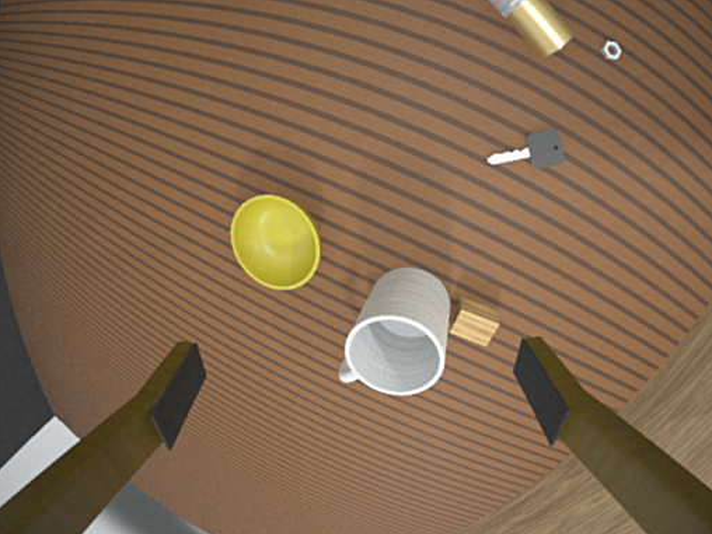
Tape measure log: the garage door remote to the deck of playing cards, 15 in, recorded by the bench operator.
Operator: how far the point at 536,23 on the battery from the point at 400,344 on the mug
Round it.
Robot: About 11 in.
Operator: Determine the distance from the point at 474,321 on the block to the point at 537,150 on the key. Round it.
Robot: Estimated: 6 in.
